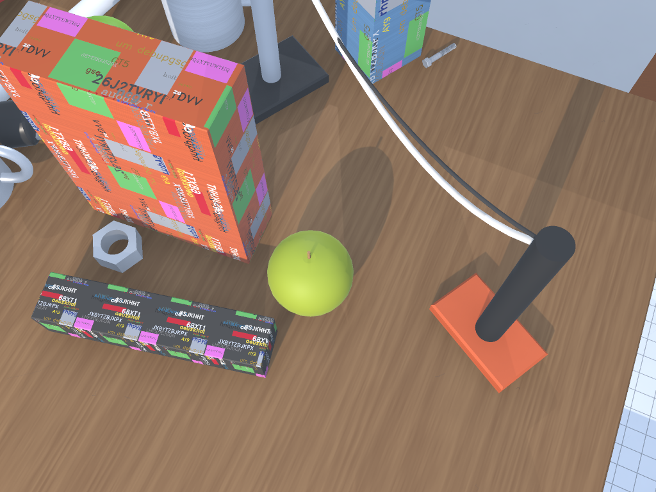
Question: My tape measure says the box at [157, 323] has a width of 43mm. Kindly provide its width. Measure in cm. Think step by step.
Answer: Real span = 4.3 cm, as given
Answer: 4.3 cm
